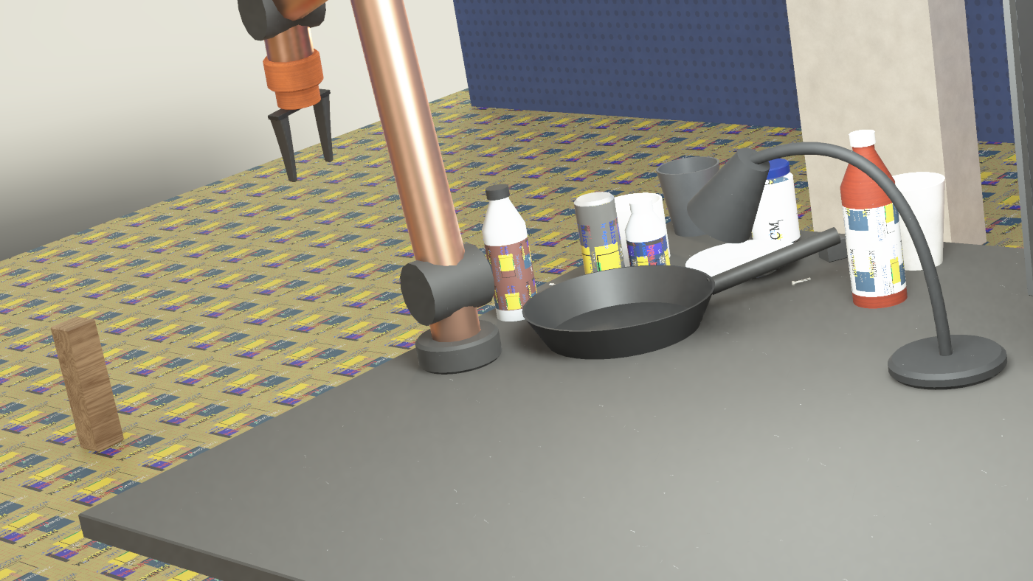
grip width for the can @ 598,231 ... 0.05 m
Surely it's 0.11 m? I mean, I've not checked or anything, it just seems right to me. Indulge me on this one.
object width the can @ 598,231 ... 0.05 m
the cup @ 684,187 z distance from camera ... 2.61 m
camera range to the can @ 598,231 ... 2.4 m
